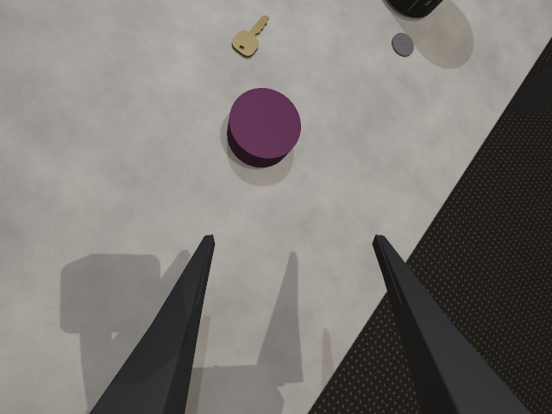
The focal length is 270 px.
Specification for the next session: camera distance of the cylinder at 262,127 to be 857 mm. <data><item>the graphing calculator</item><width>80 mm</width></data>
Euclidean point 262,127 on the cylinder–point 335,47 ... 122 mm
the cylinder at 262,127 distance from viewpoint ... 197 mm
